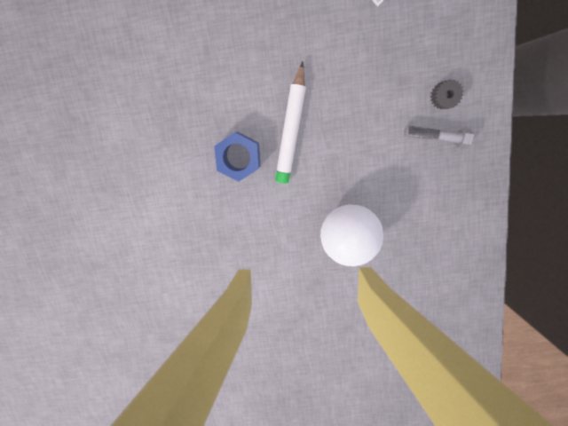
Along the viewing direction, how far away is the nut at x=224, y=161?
The depth is 293 mm.
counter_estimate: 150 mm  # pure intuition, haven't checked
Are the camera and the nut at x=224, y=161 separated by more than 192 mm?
yep
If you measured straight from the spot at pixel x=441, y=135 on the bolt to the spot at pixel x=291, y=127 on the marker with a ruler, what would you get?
About 134 mm.
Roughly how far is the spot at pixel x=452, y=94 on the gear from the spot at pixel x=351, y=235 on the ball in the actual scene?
My estimate is 153 mm.
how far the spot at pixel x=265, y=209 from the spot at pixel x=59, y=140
~208 mm
